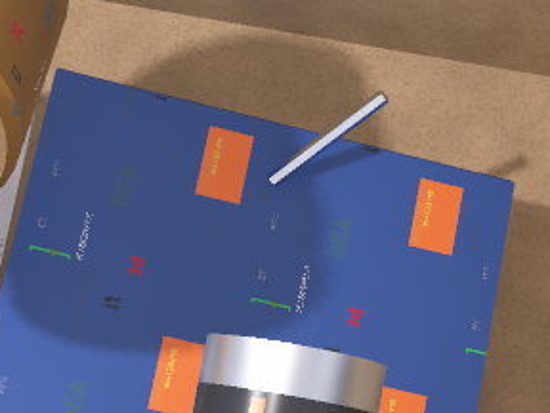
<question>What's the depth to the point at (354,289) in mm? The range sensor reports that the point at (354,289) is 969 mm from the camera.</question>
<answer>969 mm, as you mentioned.</answer>
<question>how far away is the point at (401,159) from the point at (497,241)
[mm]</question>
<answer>I get 65 mm.</answer>
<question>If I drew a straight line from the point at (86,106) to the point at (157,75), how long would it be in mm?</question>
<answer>I get 135 mm.</answer>
